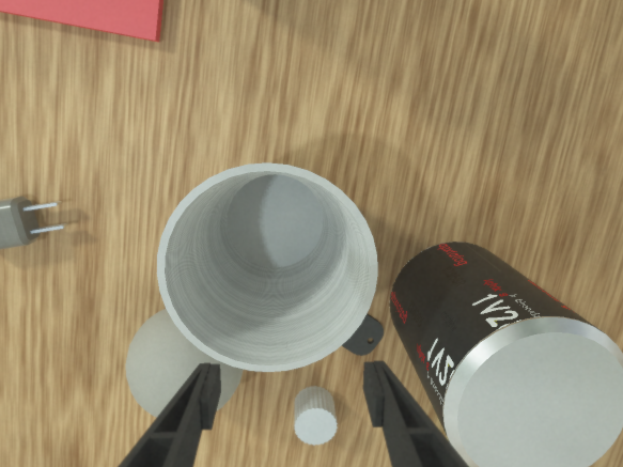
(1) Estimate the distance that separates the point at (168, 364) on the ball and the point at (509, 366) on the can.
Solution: It's about 151 mm.
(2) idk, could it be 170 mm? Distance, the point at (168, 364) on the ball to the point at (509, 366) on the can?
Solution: They're about 151 mm apart.
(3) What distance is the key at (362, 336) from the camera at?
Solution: The depth is 287 mm.
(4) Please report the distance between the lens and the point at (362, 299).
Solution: 189 mm, roughly.
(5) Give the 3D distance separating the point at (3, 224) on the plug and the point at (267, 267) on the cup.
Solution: The distance is about 140 mm.
